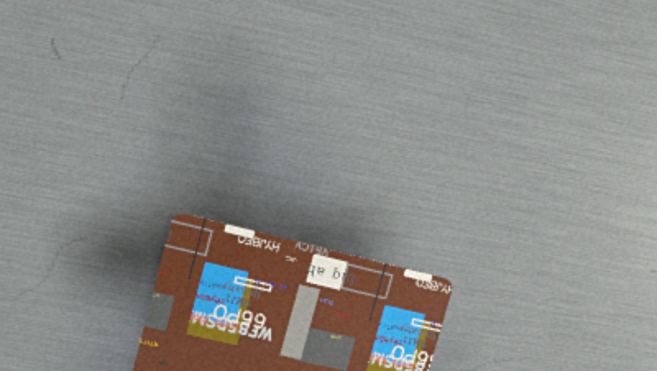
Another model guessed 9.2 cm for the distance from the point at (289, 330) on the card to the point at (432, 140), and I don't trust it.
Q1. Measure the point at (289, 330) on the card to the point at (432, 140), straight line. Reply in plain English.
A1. In the real scene, the point at (289, 330) on the card and the point at (432, 140) are separated by 7 cm, point to point.

